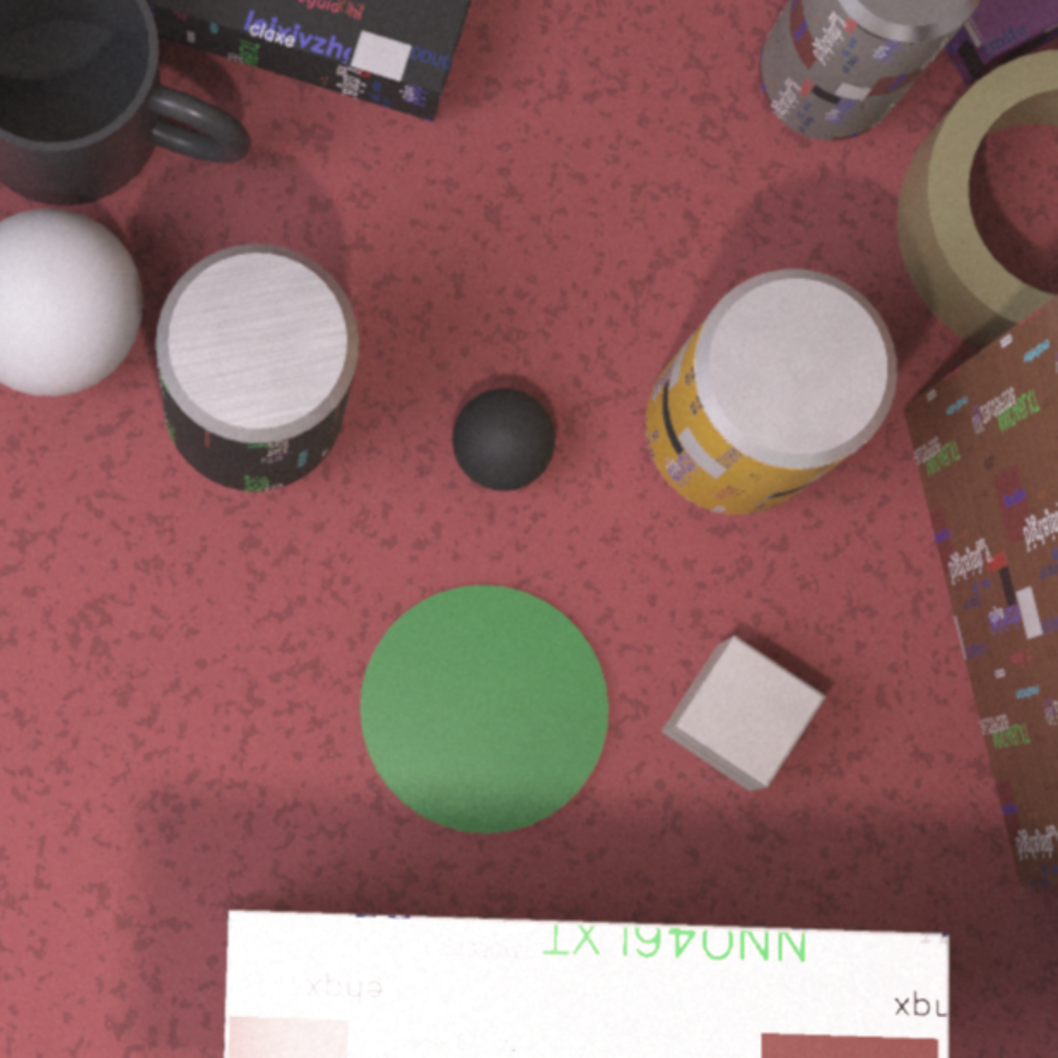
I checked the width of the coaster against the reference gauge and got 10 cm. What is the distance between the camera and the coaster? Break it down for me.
True size = 10.0 cm (from the question)
Edges: (396, 621), (572, 796)
Size in the image = sqrt((572 - 396)^2 + (796 - 621)^2) = 248 px
Focal length: about 2950 px
Distance = focal length * true size / size in the image = 2950 * 10.0 / 248 = 119.0 cm
